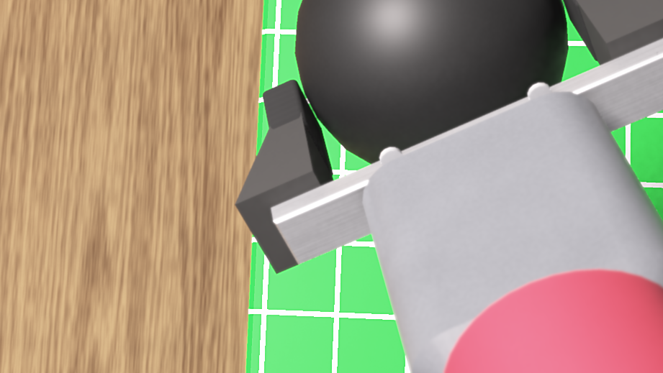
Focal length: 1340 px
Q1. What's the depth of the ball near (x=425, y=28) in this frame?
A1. 30cm.

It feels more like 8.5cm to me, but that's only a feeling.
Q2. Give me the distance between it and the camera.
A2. 30cm.

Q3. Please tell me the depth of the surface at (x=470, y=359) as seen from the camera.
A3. 22.2cm.

